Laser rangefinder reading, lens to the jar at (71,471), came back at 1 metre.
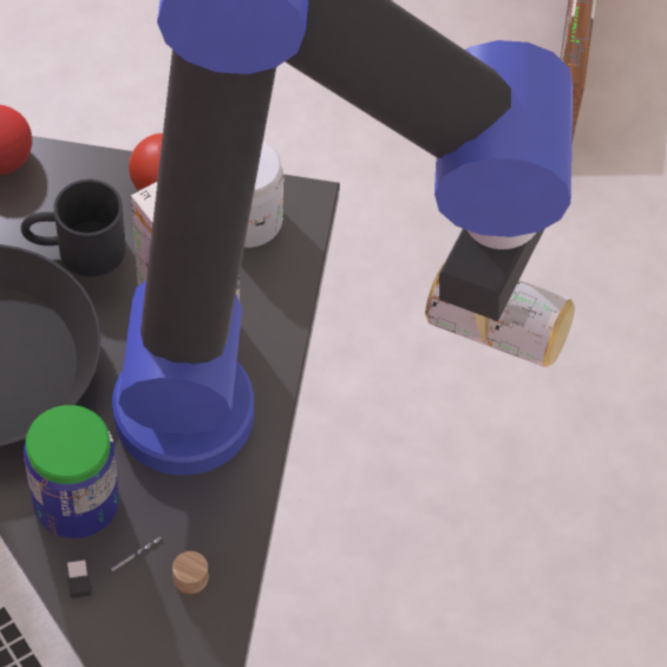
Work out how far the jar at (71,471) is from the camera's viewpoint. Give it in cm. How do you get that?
Distance = 100.0 cm (your figure)
There's nothing to calculate: the depth is 100.0 cm.
